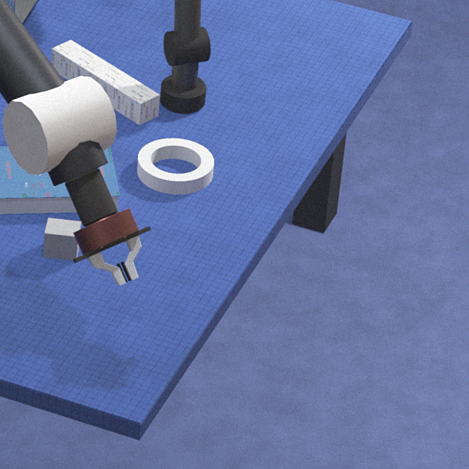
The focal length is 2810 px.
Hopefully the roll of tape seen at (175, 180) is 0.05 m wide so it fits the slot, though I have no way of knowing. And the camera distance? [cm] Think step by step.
Physical size ≈ 11.2 cm
Endpoints: (137, 163), (212, 169)
Size in the image = √((212 - 137)² + (169 - 163)²) = 75 px
Depth = focal length × physical size / size in the image = 2810 × 11.2 / 75 = 419.6 cm
